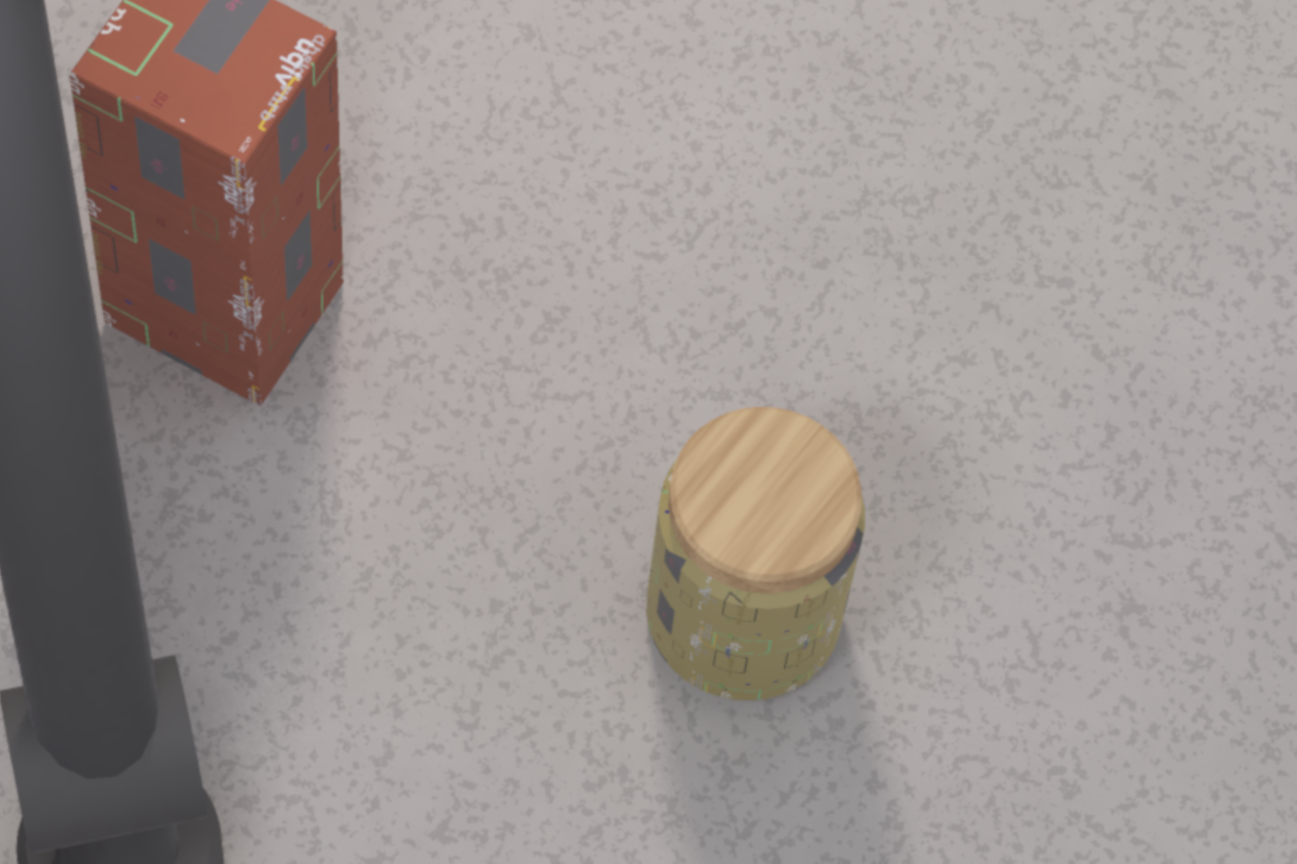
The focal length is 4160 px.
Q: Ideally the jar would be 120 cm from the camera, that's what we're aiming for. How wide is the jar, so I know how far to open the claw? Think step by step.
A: Distance from the camera ~ 153.4 cm
Edges: (655, 533), (852, 573)
Size in pixels = sqrt((852 - 655)**2 + (573 - 533)**2) = 201 px
Actual size = distance from the camera * size in pixels / focal length = 153.4 * 201 / 4160 = 7.4 cm
